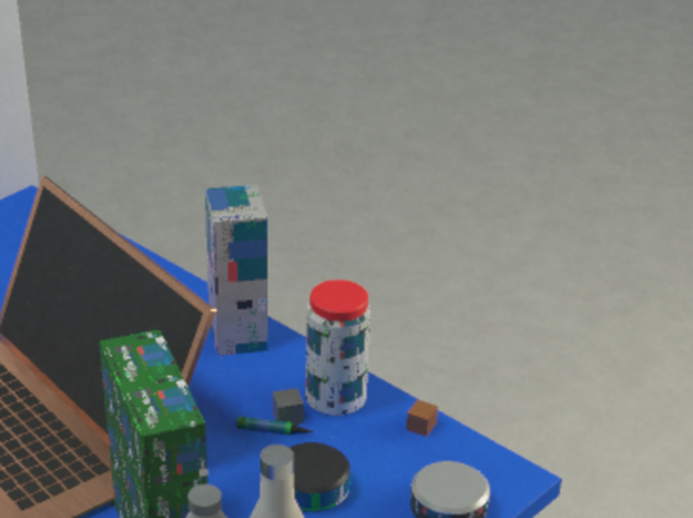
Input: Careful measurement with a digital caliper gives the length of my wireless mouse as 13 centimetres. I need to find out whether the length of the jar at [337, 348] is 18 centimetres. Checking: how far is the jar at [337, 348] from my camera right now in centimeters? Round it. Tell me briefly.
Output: 164 centimetres or so.
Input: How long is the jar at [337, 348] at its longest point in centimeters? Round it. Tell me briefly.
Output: I'd put the jar at [337, 348] at 16 centimetres.
